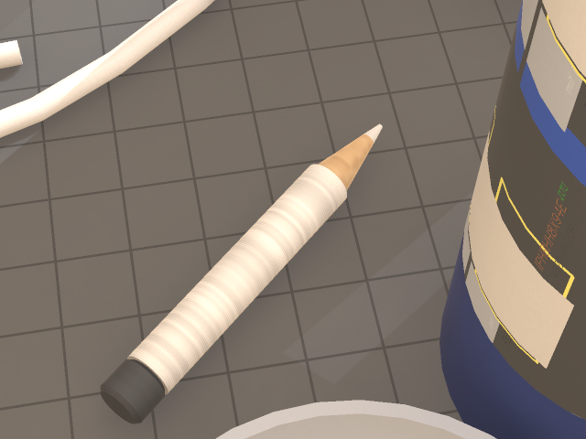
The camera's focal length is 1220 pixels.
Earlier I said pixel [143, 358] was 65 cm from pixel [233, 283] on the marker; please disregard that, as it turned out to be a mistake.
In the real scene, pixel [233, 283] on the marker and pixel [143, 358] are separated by 2.7 cm, point to point.
